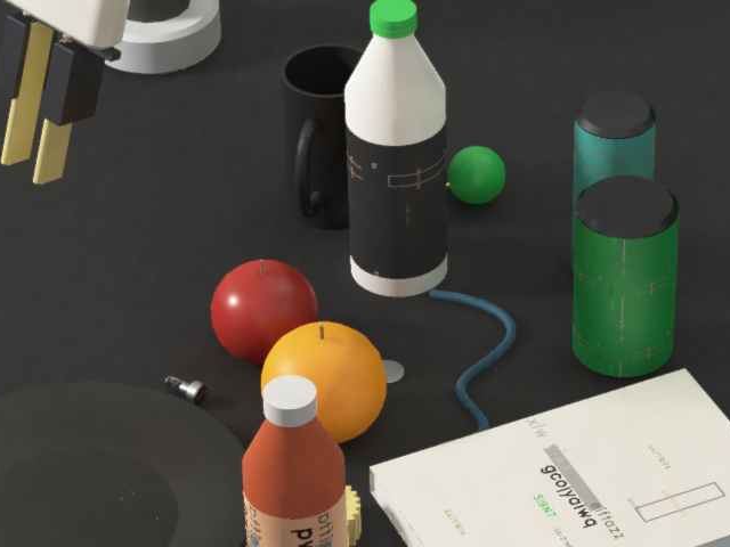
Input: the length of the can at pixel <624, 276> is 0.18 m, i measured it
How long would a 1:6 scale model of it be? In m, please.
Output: 0.03 m
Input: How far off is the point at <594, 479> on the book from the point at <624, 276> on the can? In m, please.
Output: 0.19 m
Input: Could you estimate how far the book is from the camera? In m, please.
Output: 2.53 m
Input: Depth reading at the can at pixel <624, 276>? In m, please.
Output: 2.6 m
